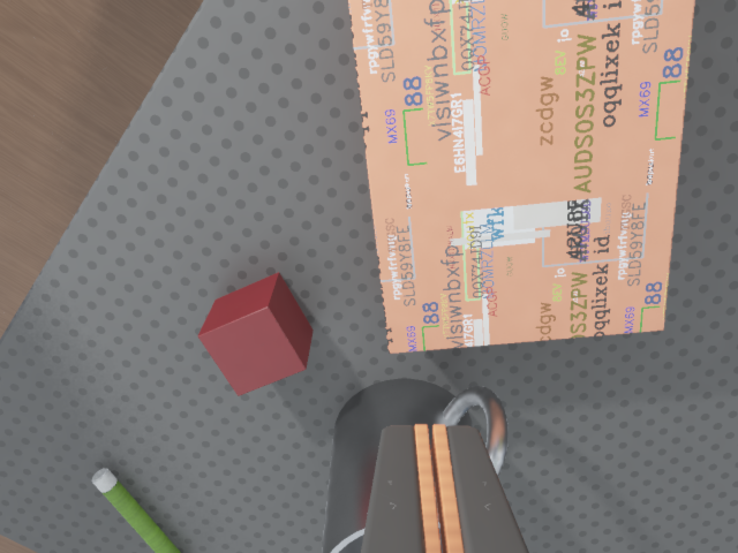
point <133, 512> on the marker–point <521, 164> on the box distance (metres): 0.325
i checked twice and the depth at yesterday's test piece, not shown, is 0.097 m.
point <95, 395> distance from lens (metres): 0.394
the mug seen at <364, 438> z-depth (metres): 0.347
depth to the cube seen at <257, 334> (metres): 0.327
